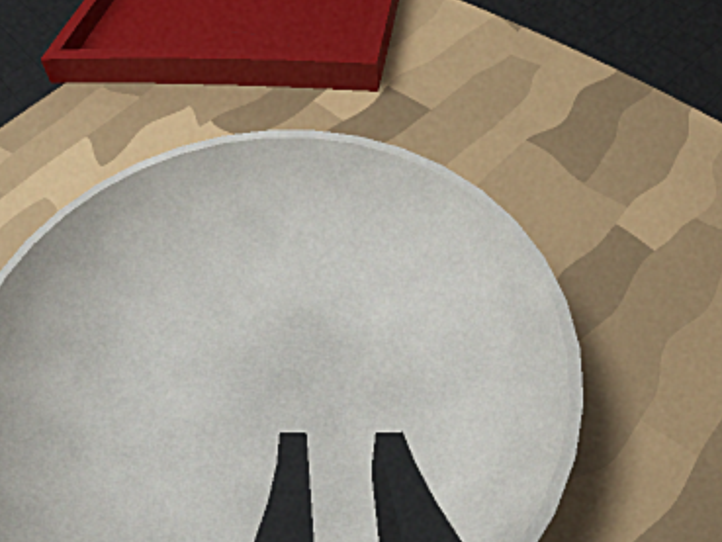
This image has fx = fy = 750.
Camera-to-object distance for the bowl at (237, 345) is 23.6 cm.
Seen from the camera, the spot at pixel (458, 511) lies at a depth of 18.9 cm.
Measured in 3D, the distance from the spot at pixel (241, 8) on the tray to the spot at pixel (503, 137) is 15.5 cm.
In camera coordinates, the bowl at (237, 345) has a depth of 23.6 cm.
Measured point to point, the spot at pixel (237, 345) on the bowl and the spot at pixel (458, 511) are 9 cm apart.
